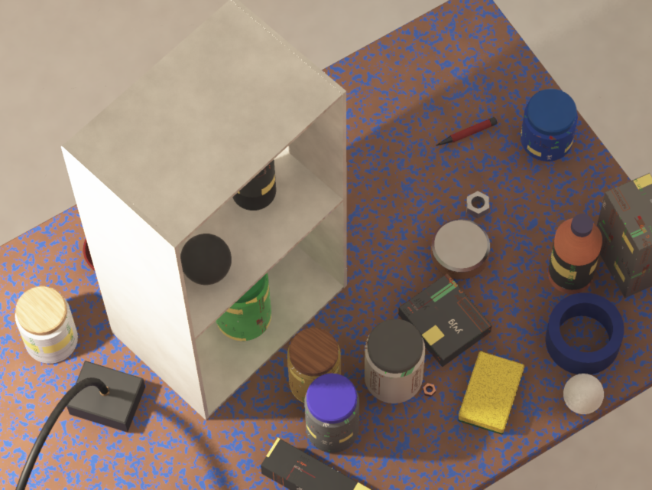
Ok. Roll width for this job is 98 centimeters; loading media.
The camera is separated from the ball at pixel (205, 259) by 262 centimeters.
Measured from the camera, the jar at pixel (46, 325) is 285 centimeters away.
